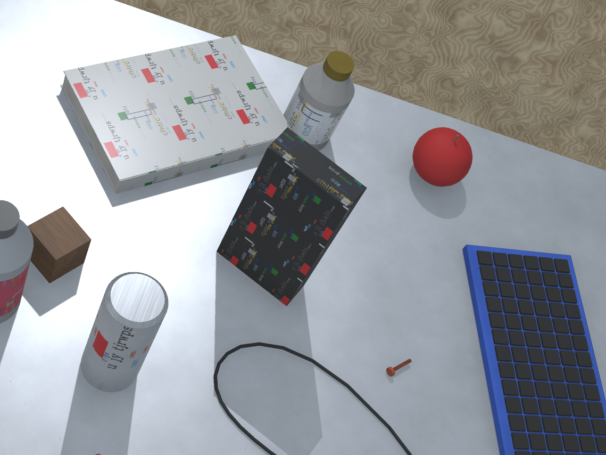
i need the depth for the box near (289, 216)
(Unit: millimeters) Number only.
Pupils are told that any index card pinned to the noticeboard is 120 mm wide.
1035

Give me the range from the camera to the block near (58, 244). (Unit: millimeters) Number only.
1032

